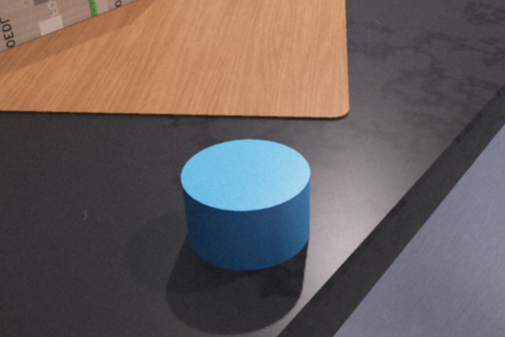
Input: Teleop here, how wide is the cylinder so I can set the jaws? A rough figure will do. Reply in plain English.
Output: Around 4 cm, I'd say.
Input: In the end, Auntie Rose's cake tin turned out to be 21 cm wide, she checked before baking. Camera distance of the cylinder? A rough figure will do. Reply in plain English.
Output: Its depth is about 21 cm.
